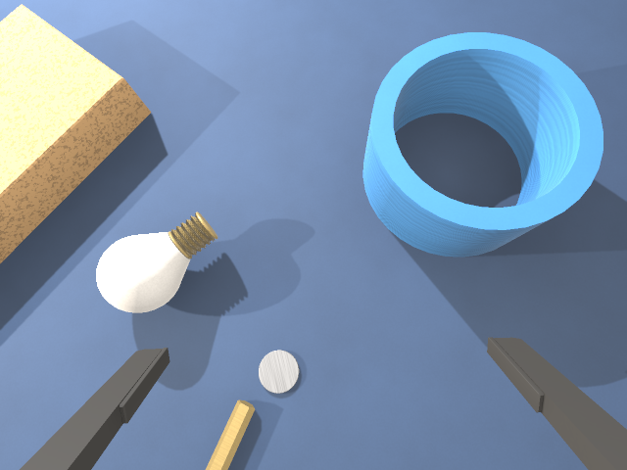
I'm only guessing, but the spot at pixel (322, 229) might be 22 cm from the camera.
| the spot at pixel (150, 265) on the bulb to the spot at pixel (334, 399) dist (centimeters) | 10.4 |
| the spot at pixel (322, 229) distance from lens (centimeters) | 19.3 |
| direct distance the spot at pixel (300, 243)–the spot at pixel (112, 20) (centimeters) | 20.1 |
